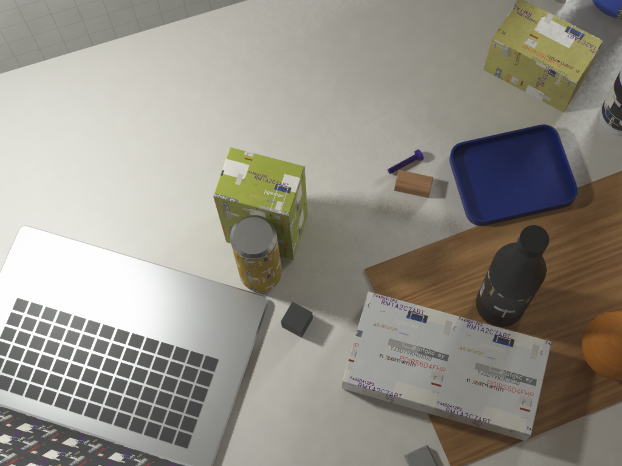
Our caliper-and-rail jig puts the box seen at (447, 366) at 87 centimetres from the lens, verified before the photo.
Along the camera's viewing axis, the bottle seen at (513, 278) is 80 centimetres out.
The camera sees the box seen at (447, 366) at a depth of 87 centimetres.
